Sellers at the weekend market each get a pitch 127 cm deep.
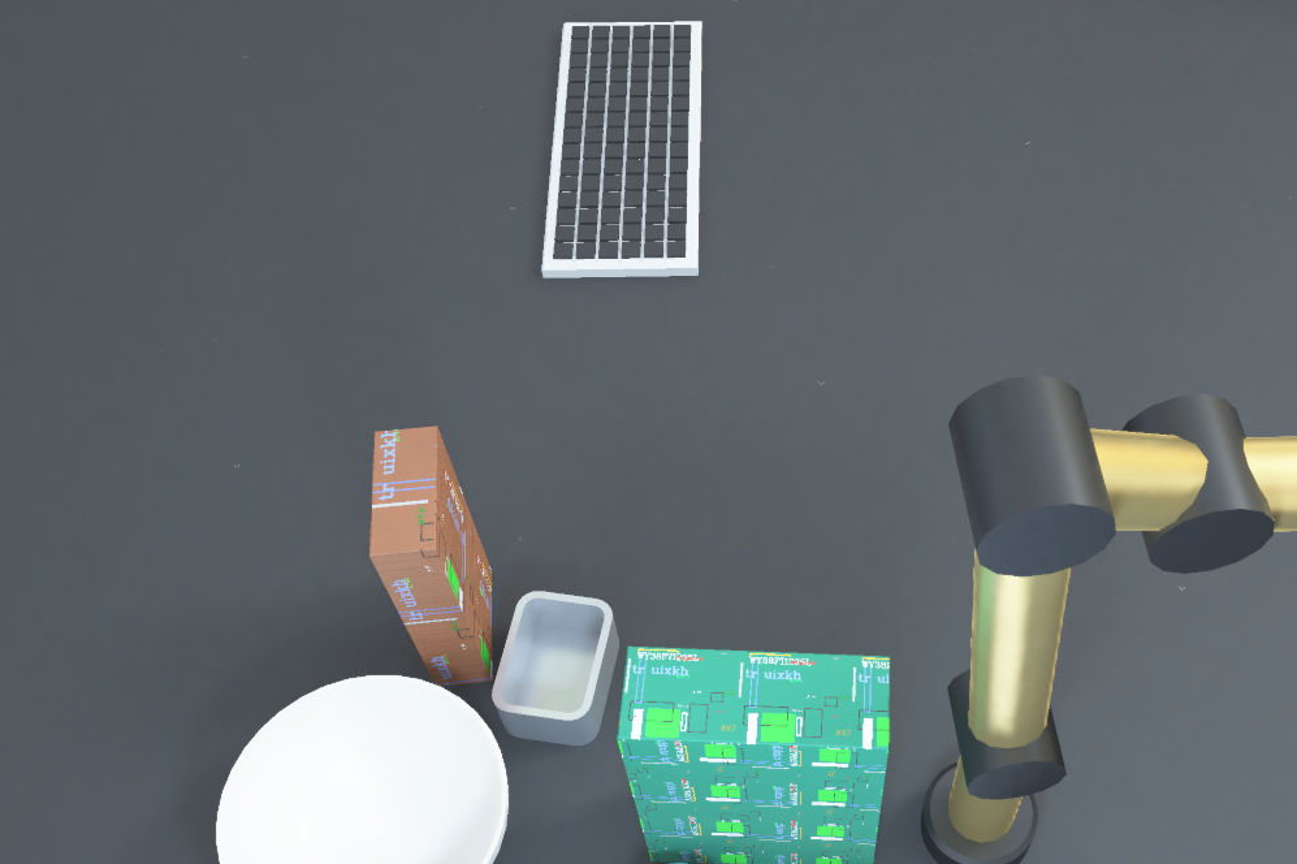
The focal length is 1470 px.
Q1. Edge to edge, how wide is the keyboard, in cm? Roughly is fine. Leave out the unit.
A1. 13

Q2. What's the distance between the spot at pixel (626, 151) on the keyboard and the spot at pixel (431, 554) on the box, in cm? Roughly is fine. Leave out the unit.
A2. 54

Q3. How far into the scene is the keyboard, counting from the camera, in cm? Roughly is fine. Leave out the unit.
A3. 129

